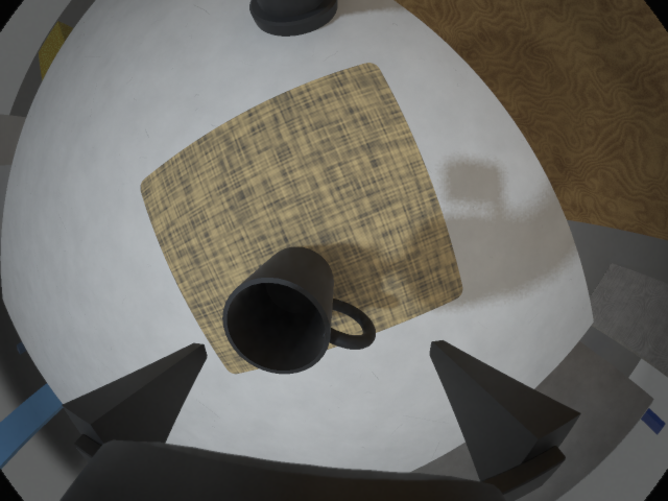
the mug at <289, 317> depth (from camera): 0.218 m
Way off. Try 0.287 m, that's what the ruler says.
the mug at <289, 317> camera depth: 0.287 m
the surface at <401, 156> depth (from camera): 0.266 m
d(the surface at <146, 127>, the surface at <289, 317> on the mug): 0.344 m
